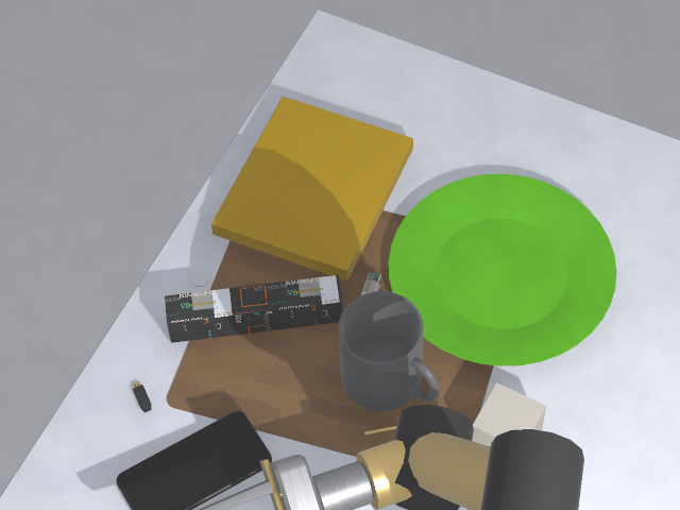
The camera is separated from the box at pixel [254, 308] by 188 centimeters.
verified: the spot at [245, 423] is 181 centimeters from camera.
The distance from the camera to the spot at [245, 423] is 181 centimeters.
